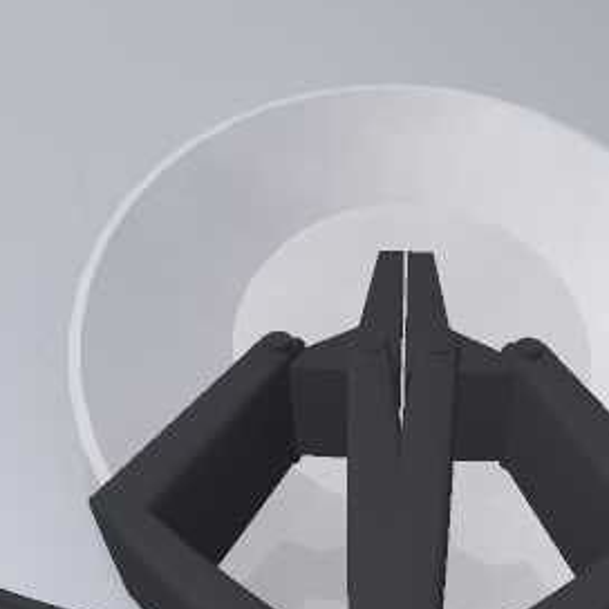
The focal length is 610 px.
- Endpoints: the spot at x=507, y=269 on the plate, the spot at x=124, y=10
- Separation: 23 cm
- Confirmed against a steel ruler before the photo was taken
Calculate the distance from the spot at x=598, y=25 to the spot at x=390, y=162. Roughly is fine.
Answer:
Approximately 17 cm
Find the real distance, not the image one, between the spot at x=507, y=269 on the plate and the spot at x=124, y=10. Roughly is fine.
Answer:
23 cm
